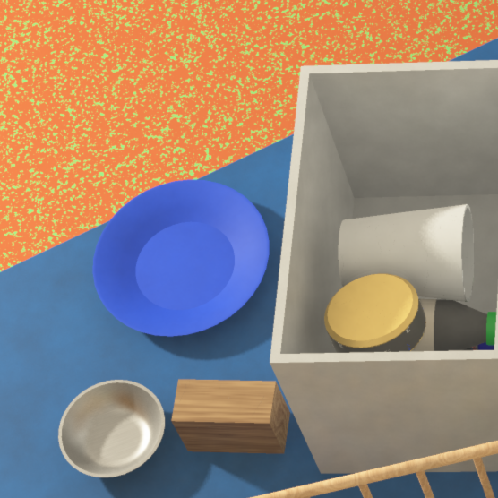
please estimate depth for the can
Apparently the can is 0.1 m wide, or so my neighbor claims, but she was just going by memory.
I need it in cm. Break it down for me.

Real size ≈ 8.8 cm
Edge pixels: (325, 313), (423, 312)
Size in the image = √((423 − 325)² + (313 − 312)²) = 98 px
Focal length ≈ 2750 px
Distance = focal length × real size / size in the image = 2750 × 8.8 / 98 = 246.9 cm
